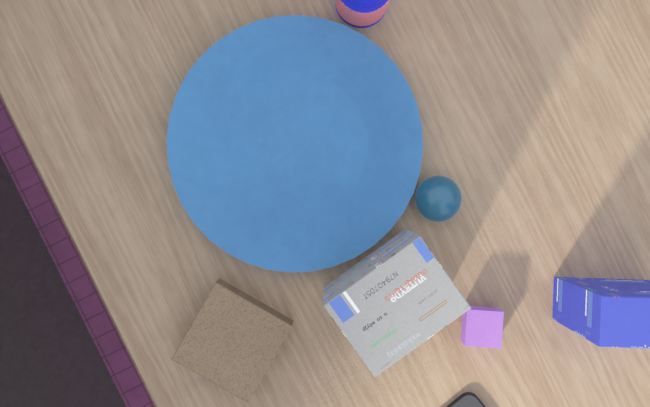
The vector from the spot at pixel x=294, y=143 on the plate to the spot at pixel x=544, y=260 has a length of 258 millimetres.
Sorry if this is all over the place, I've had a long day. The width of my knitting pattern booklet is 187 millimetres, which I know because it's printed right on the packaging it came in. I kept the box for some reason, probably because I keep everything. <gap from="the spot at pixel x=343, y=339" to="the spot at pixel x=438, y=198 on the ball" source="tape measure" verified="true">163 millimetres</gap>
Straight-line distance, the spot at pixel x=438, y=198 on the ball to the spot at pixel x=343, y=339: 163 millimetres.
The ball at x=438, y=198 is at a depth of 996 millimetres.
